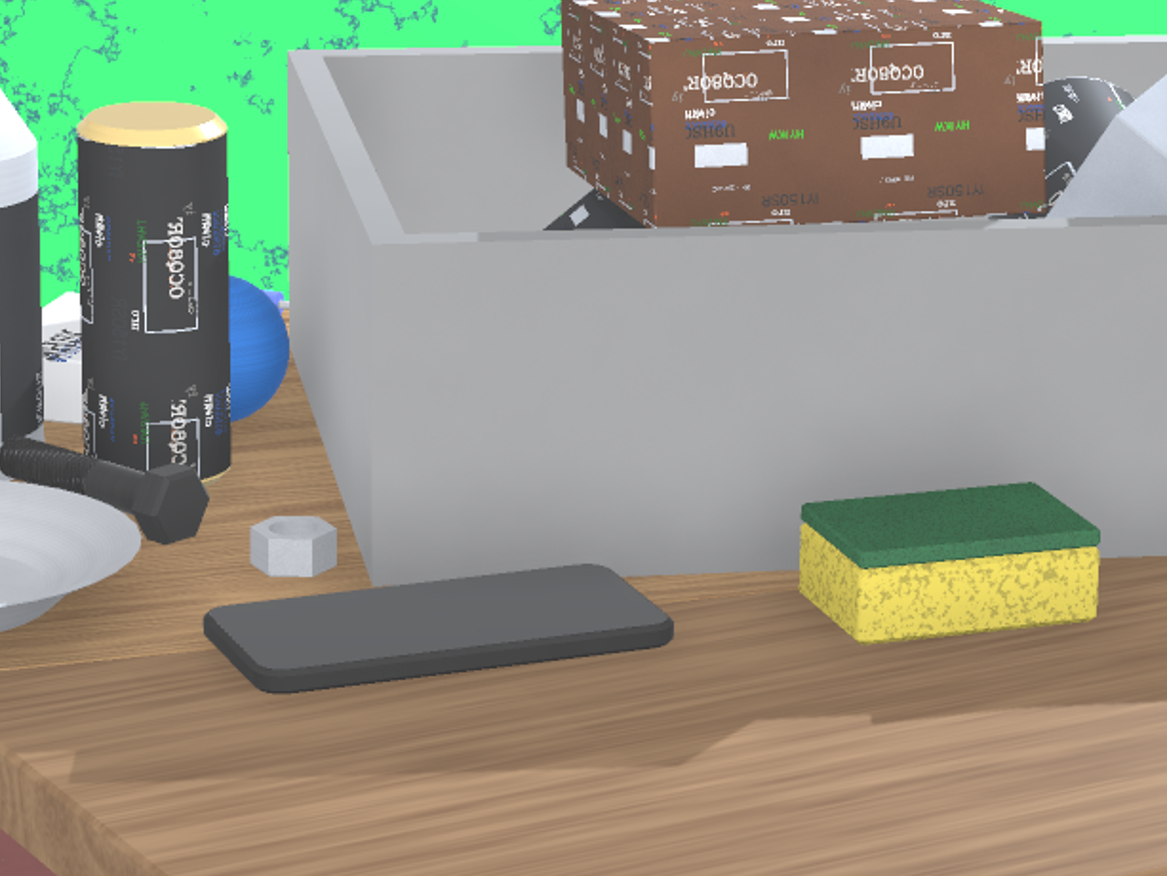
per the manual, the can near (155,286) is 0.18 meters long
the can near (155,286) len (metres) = 0.18
